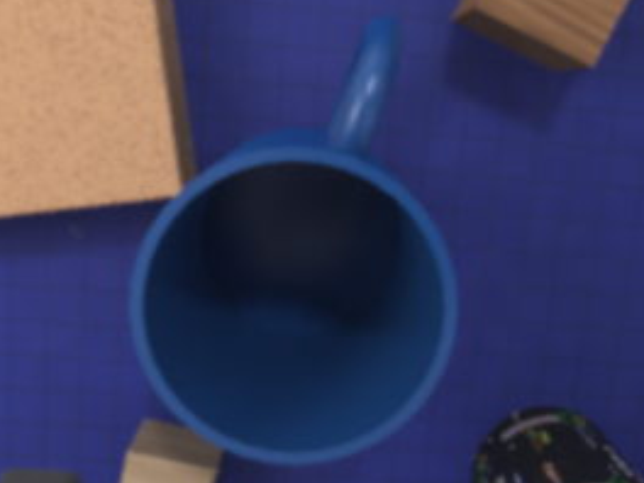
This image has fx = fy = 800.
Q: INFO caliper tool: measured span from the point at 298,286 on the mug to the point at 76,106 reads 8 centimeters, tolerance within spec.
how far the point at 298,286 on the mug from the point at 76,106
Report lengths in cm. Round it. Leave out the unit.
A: 8
